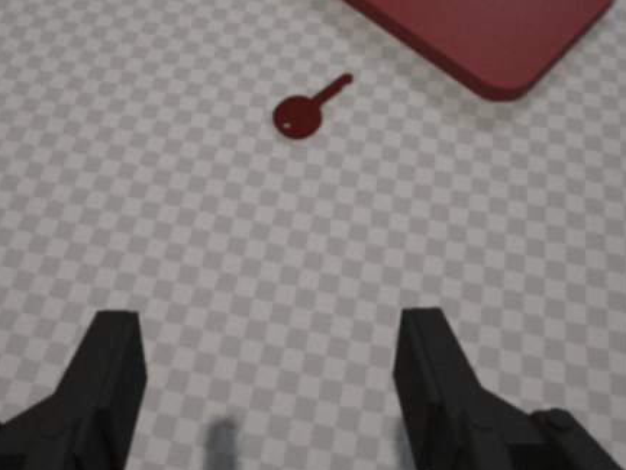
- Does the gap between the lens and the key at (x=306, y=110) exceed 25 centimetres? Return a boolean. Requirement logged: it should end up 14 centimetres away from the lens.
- True.
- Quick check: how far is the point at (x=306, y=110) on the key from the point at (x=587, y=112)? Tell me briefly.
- They're about 15.5 centimetres apart.
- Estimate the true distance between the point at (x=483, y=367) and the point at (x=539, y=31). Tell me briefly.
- Close to 20.1 centimetres.
